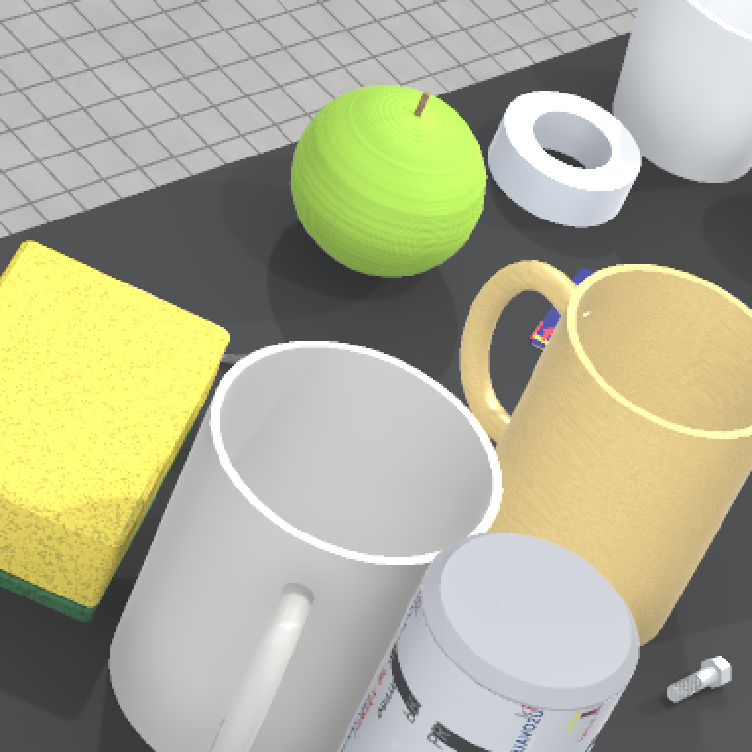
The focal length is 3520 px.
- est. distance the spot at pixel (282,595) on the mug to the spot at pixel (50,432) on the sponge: 13 centimetres
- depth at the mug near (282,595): 100.9 centimetres
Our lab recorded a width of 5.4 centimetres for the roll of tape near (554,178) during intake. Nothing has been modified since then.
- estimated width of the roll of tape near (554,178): 5.4 centimetres
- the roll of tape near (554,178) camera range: 132 centimetres
